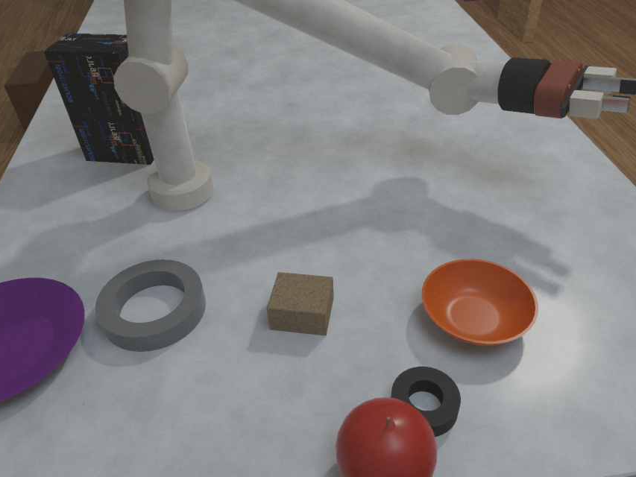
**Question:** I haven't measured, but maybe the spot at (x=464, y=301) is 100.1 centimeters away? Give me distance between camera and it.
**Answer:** 59.9 centimeters

